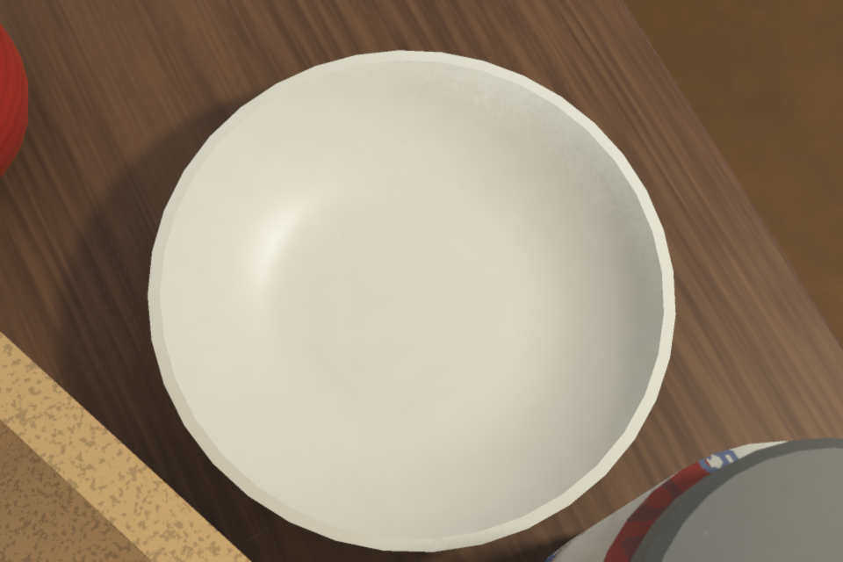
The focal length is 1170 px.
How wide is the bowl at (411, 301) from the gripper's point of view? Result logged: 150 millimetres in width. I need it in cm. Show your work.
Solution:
True size ≈ 15.0 cm (your figure)
So the width is 15.0 cm.
